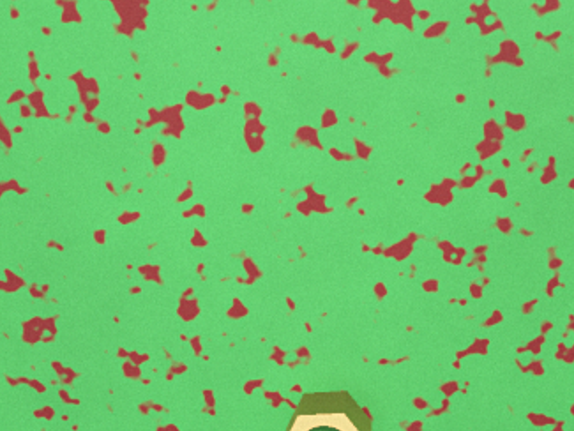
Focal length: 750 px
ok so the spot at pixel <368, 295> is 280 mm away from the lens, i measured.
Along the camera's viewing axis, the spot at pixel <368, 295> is 280 mm out.
